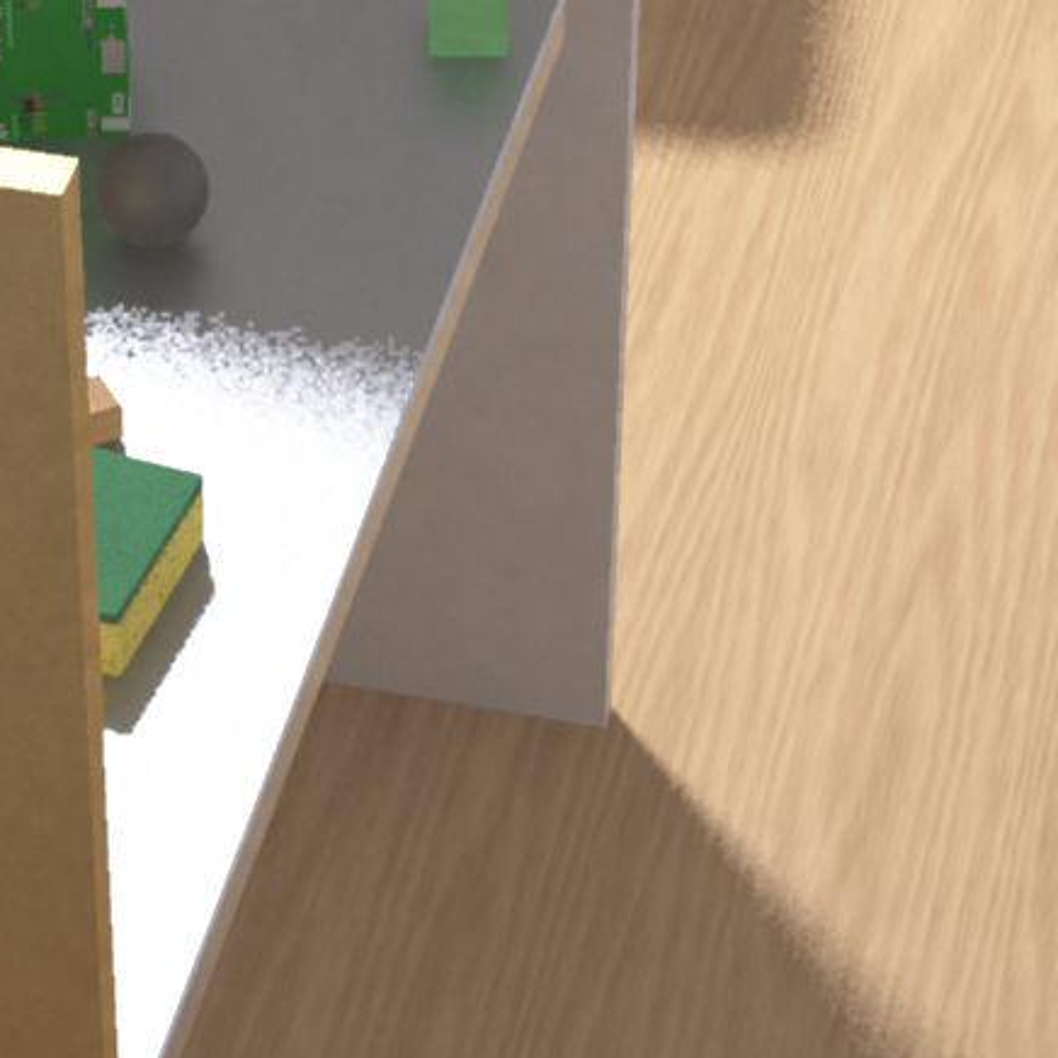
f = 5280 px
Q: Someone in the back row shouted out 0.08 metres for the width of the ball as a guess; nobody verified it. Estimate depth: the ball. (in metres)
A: Maybe 2.57 metres.
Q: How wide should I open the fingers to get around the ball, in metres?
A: roughly 0.06 metres
